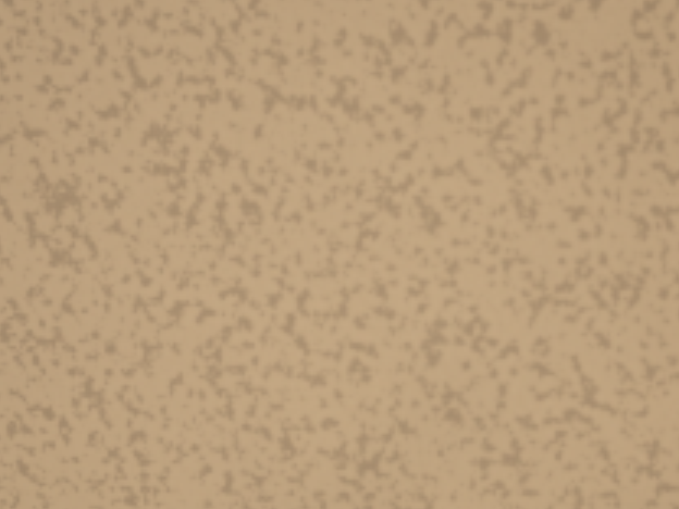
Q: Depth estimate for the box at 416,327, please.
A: ~10.5 centimetres
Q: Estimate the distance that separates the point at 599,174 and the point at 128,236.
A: ~7.2 centimetres
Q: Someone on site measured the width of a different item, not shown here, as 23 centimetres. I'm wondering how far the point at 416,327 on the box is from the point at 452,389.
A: ~1.1 centimetres
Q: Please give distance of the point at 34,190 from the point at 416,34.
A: ~6.2 centimetres
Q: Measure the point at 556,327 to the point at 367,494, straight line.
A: ~4.1 centimetres
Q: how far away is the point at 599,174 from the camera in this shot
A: ~9.7 centimetres
